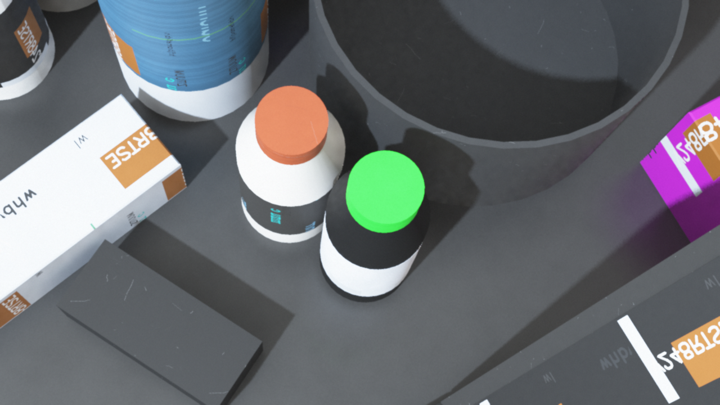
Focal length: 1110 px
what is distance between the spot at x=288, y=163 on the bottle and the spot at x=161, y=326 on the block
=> ~11 cm
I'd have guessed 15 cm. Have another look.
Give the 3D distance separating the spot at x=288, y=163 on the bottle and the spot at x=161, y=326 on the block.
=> ~11 cm
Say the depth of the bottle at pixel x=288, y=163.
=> ~46 cm
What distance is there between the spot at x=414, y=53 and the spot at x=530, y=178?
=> ~10 cm
